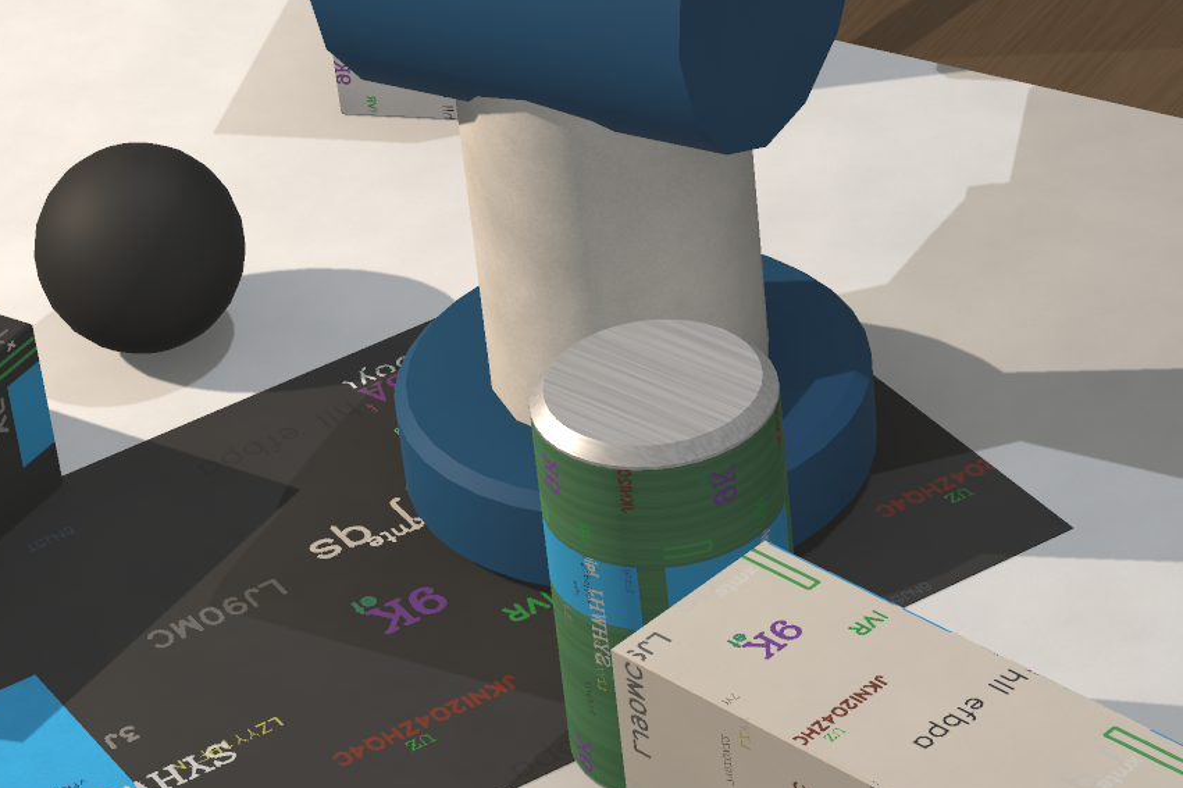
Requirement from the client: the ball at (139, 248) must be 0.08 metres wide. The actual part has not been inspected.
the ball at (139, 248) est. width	0.07 metres
